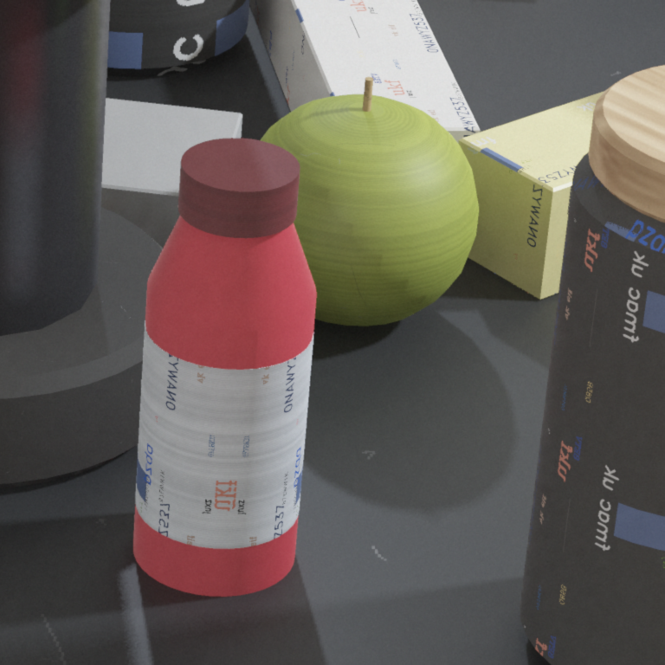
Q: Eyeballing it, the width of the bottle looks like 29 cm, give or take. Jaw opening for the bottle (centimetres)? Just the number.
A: 4.3
